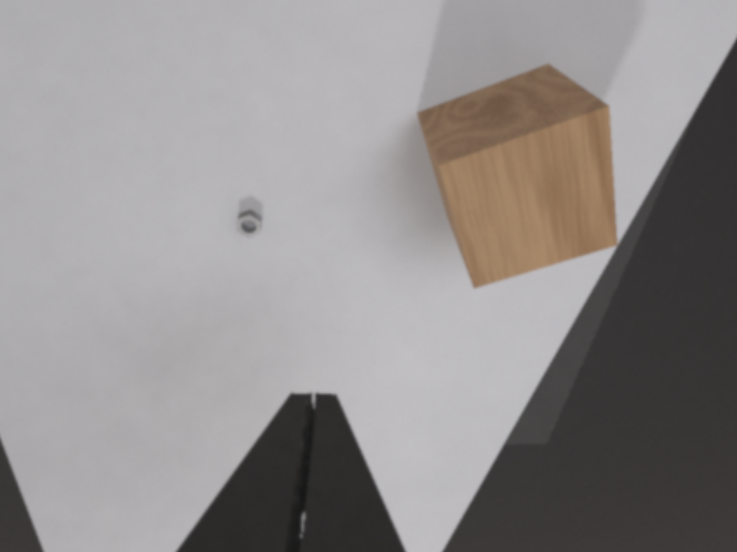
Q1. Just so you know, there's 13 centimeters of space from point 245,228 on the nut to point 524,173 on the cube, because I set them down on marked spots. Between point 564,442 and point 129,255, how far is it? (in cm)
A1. 207.5 centimeters

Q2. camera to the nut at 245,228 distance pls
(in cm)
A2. 23.7 centimeters

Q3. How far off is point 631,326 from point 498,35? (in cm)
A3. 167.3 centimeters

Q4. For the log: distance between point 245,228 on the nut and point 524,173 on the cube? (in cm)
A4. 13 centimeters

